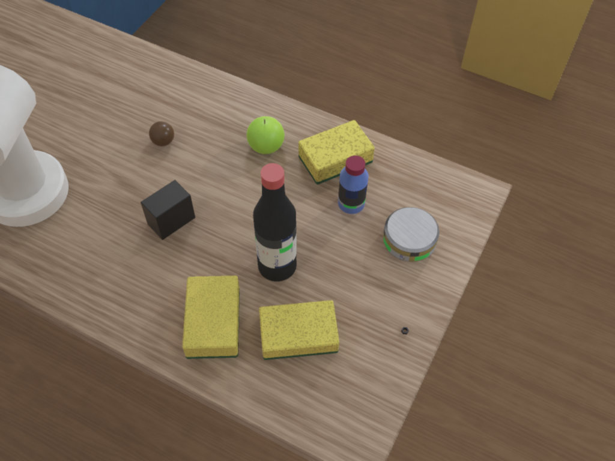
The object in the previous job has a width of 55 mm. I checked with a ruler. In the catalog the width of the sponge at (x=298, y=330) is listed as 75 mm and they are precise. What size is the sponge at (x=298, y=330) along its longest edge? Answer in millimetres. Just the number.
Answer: 107
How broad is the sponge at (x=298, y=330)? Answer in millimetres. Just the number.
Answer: 75
